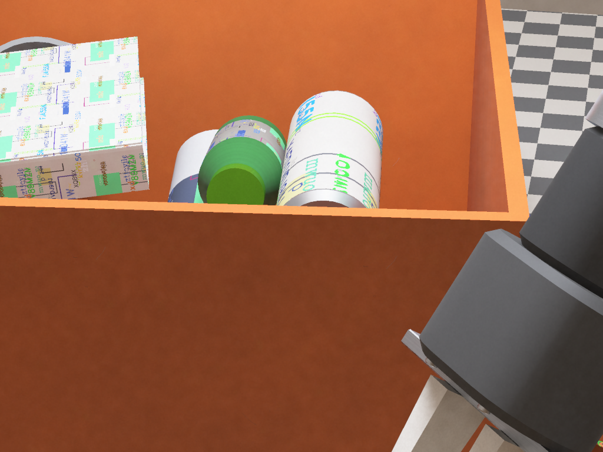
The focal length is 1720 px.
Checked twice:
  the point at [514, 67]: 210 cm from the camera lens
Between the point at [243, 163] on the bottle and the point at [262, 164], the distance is 1.8 cm.
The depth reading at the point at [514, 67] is 210 cm.
